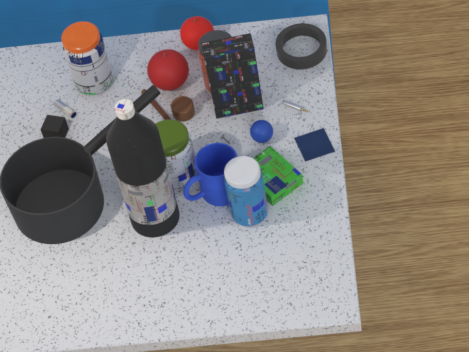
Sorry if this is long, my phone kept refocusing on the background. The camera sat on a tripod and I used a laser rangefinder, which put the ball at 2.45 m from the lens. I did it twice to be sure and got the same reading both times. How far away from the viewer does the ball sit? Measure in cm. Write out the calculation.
Distance = 245.0 cm (from the question)
So the depth is 245.0 cm.
